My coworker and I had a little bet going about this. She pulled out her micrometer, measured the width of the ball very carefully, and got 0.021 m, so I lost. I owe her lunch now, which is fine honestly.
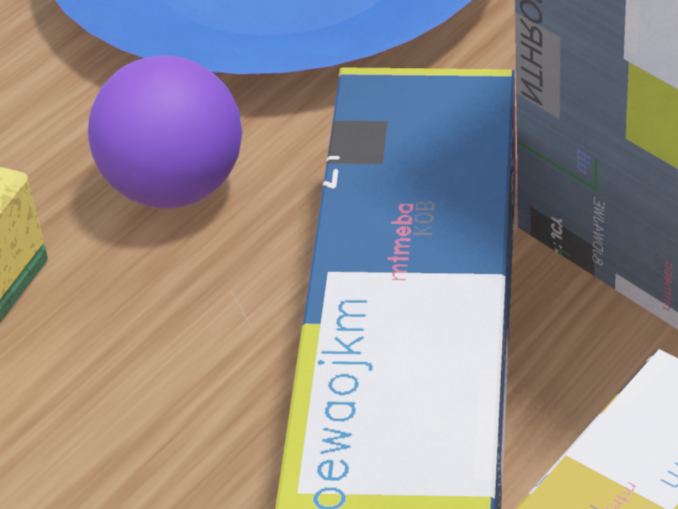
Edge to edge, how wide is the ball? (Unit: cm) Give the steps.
True size ~ 2.1 cm, as given
Answer: 2.1 cm
